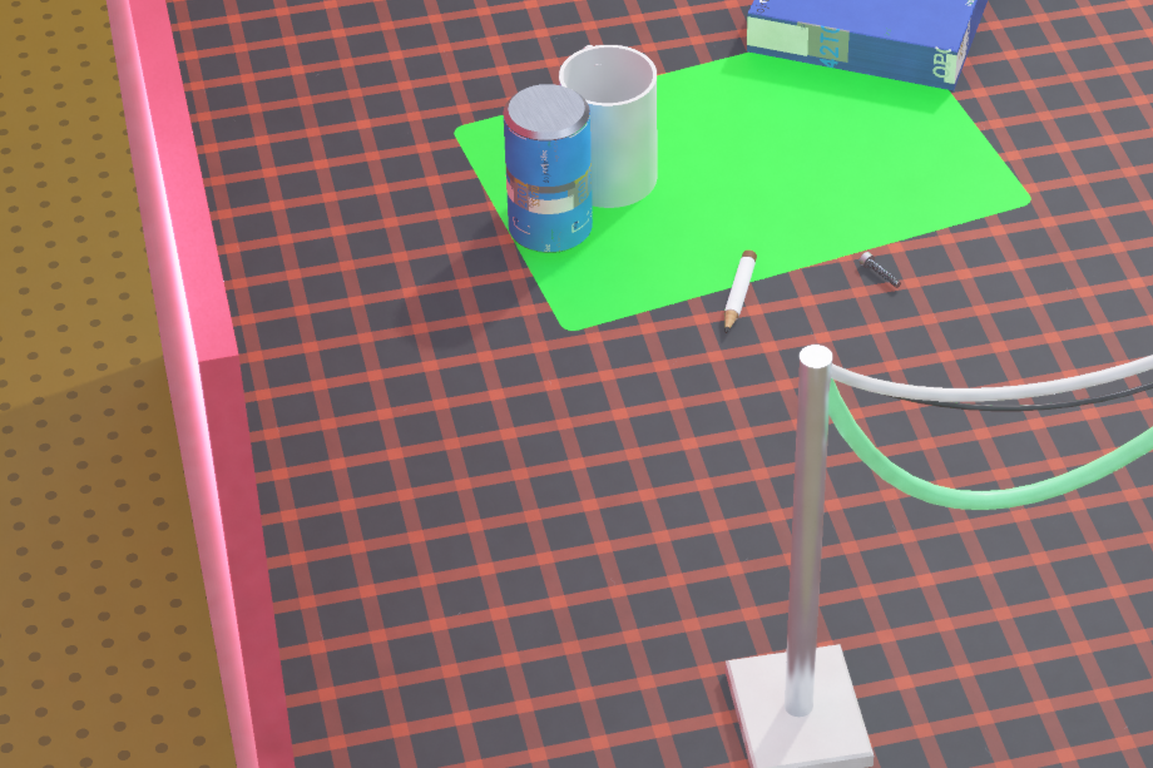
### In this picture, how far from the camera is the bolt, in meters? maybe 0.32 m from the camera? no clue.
I'd say 2.24 m.

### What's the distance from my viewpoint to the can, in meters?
Roughly 2.21 m from the viewpoint.

